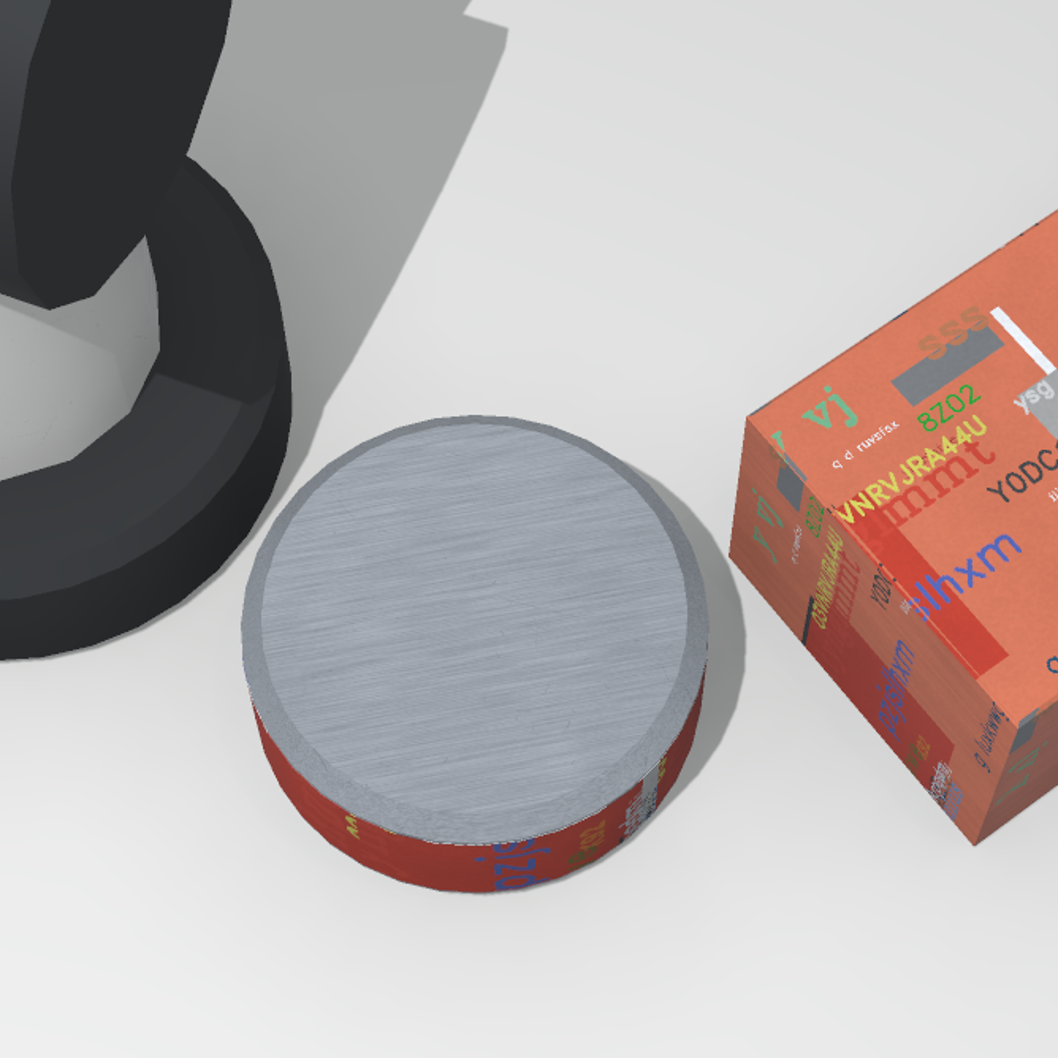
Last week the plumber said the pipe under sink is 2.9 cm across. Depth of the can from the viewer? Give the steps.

Actual size ≈ 8.3 cm
Edge pixels: (243, 654), (707, 654)
Apparent size = 707 - 243 = 464 px
Focal length ≈ 2970 px
Distance from the camera = focal length × actual size / apparent size = 2970 × 8.3 / 464 = 53.1 cm
